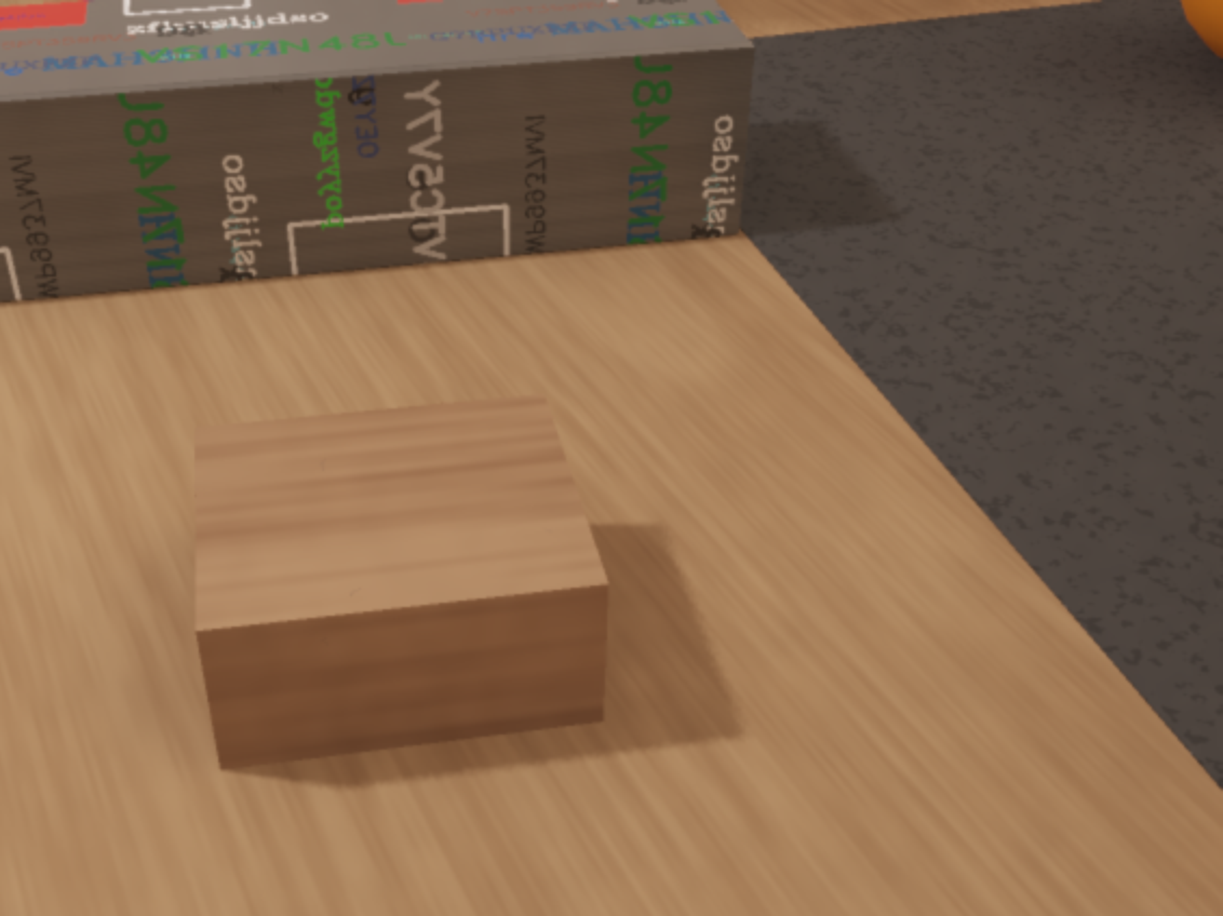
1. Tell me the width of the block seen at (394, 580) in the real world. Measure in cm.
about 4.6 cm
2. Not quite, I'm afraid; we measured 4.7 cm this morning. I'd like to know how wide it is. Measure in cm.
4.7 cm
